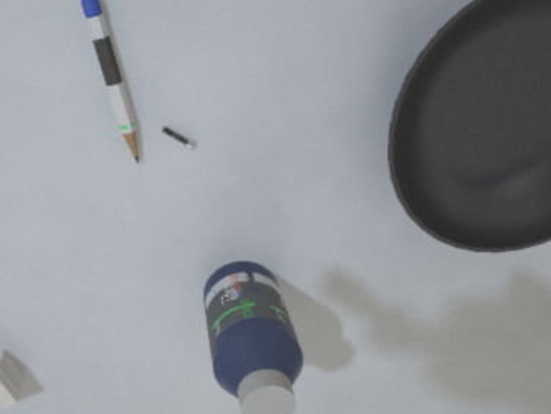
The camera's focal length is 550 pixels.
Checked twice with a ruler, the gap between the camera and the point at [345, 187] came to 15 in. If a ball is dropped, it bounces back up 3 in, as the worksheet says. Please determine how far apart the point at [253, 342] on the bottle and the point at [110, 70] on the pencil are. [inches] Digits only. 6.9
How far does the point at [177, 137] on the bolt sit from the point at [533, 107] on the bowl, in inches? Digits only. 8.9
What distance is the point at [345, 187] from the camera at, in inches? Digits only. 15
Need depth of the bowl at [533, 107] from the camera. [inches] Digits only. 14.9
